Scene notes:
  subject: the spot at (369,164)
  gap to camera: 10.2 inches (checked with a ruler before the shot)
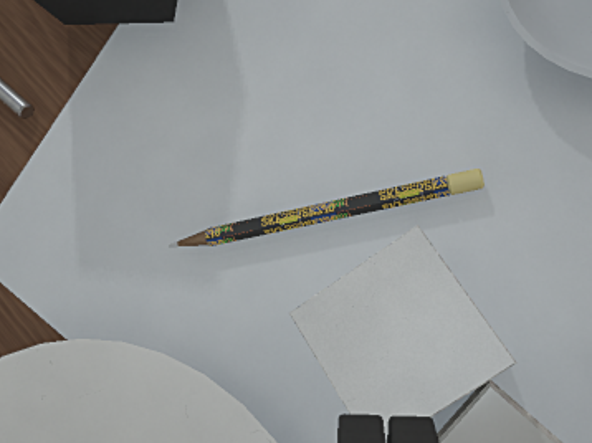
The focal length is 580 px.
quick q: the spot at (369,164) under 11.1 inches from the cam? Yes.
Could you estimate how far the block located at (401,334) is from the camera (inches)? Depth: 7.4 inches.
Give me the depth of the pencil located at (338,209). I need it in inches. 9.9 inches from the camera.
